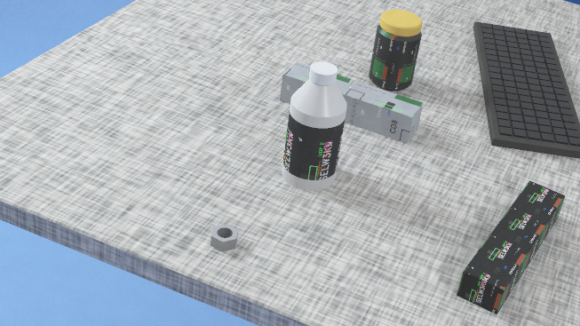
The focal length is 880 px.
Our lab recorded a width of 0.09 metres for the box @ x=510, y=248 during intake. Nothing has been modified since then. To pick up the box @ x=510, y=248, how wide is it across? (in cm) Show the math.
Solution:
True size ≈ 9.0 cm (your figure)
So the width is 9.0 cm.
